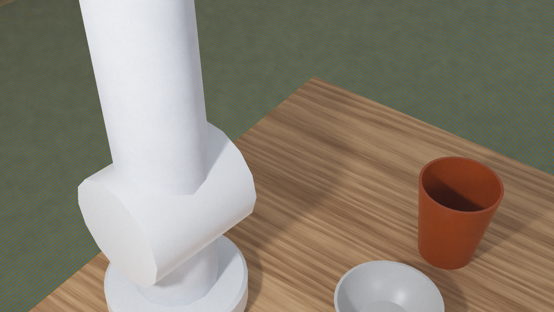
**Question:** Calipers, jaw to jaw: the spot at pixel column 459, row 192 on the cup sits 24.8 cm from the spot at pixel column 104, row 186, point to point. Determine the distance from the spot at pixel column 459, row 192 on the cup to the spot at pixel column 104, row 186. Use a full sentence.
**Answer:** A straight line from the spot at pixel column 459, row 192 on the cup to the spot at pixel column 104, row 186 would be 24.8 cm long.

